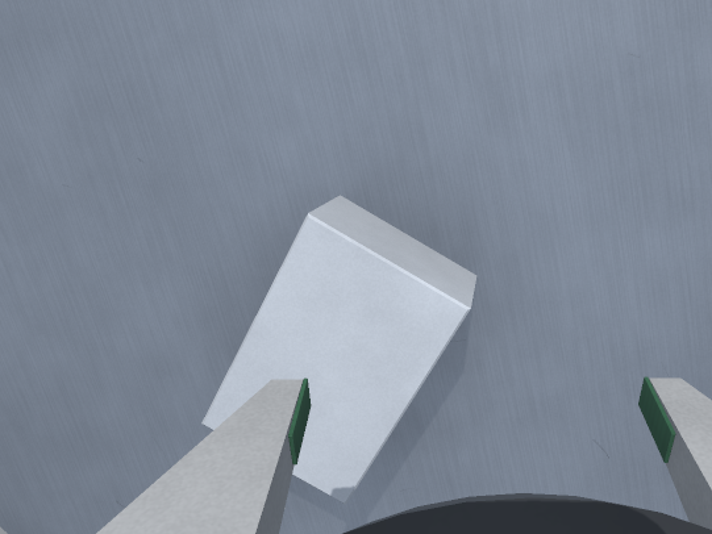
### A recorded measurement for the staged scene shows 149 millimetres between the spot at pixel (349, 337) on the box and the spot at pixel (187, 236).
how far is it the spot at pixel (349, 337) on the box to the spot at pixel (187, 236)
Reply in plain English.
That's given as 149 millimetres.

